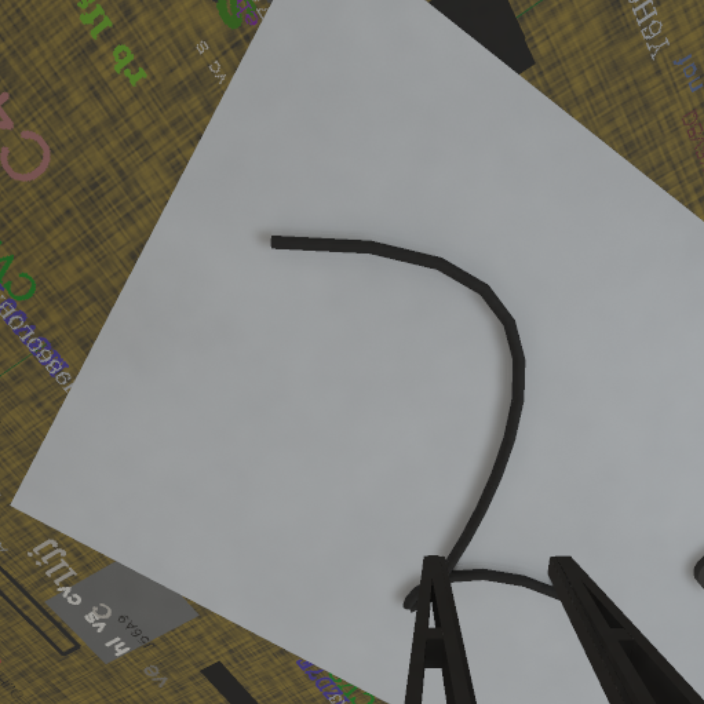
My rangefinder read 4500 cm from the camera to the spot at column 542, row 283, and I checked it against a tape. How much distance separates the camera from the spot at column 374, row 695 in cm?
About 26 cm
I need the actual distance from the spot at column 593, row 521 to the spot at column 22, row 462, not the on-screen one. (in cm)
About 27 cm
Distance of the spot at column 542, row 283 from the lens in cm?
Roughly 20 cm. The 4500 cm figure must have the wrong number or unit.
